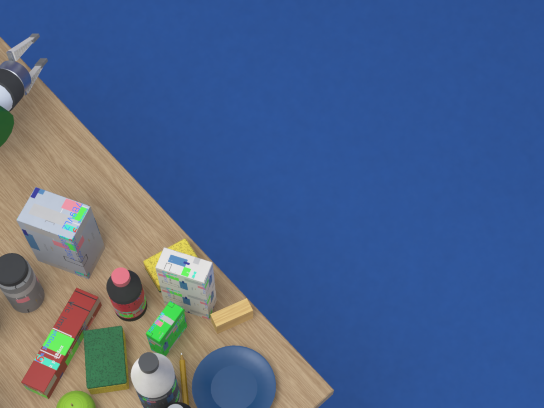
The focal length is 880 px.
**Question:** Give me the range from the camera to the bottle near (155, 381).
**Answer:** 1.34 m

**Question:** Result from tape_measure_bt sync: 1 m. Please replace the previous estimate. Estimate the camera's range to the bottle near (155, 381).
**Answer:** 1 m

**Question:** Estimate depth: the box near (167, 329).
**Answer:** 1.08 m

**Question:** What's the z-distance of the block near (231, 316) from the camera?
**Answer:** 1.13 m

